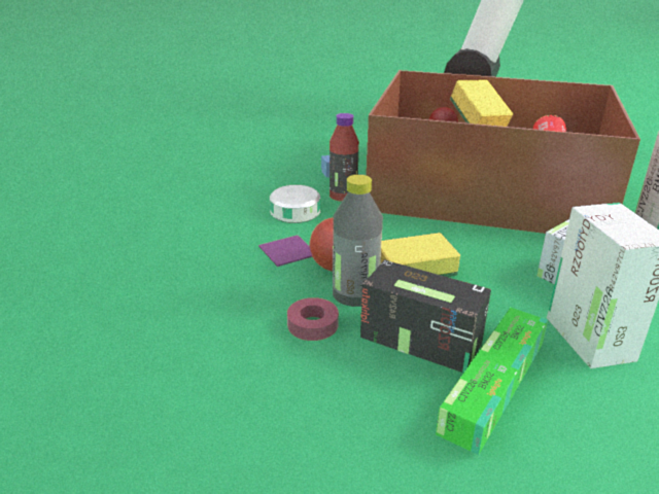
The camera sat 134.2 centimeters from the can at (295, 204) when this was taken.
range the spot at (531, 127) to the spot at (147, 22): 267.1 centimeters.
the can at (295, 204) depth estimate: 134.2 centimeters.
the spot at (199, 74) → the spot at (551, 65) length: 153.3 centimeters.
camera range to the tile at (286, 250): 125.2 centimeters.
